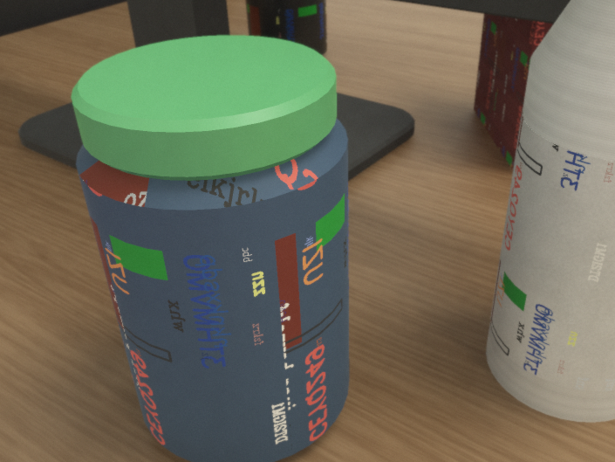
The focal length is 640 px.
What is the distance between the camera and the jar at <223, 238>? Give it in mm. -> around 154 millimeters
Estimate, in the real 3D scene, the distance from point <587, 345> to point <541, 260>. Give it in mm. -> around 31 millimeters
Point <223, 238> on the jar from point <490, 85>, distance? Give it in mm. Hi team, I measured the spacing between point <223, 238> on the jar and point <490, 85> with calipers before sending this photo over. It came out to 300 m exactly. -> Roughly 295 millimeters. The 300 m figure must have the wrong number or unit.
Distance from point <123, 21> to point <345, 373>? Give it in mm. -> around 566 millimeters
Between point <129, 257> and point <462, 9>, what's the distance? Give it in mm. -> around 189 millimeters
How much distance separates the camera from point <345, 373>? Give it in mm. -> around 213 millimeters
